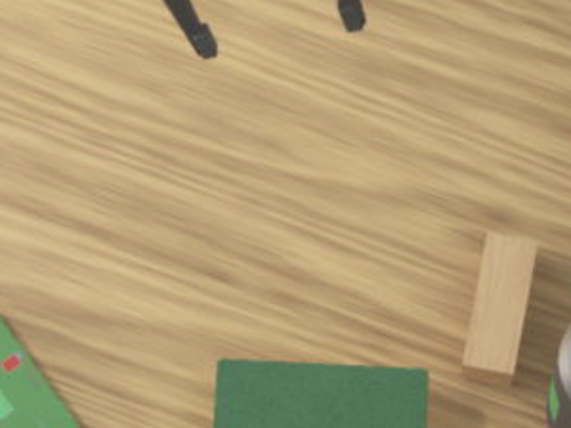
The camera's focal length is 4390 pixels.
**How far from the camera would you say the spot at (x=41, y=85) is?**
2.27 meters

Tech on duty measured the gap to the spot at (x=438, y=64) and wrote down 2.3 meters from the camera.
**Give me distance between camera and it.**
2.3 meters

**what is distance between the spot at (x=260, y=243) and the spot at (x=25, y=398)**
0.15 meters

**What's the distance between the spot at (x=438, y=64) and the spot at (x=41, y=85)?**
0.21 meters

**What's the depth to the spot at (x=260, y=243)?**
2.28 meters

